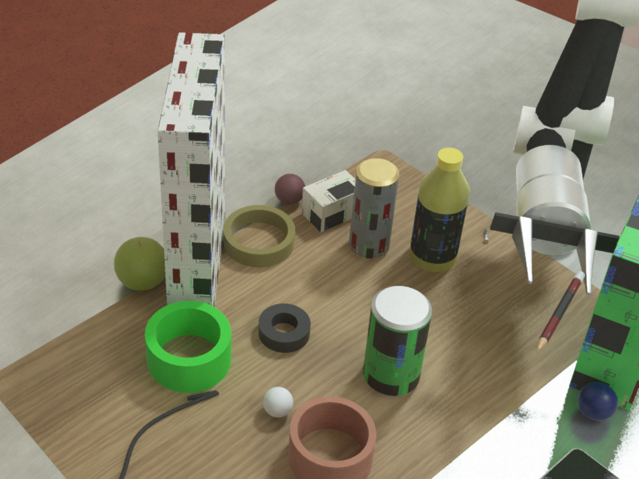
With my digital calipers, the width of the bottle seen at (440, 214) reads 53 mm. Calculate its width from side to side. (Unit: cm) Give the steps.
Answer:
True span = 5.3 cm (as stated)
There's nothing to calculate: the width is 5.3 cm.
